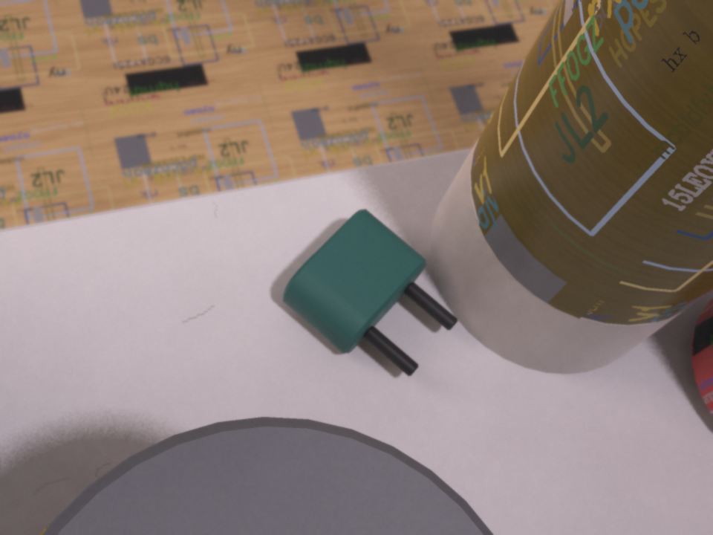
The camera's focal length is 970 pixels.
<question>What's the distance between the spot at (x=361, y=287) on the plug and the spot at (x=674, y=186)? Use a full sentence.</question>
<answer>As the crow flies, the spot at (x=361, y=287) on the plug to the spot at (x=674, y=186) is 9.8cm.</answer>
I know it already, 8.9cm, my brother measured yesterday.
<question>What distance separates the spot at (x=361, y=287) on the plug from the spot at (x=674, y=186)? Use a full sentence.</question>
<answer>Going straight from the spot at (x=361, y=287) on the plug to the spot at (x=674, y=186) covers 8.9cm.</answer>
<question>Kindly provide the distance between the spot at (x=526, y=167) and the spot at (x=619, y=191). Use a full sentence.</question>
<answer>The vector from the spot at (x=526, y=167) to the spot at (x=619, y=191) has a length of 2.6cm.</answer>
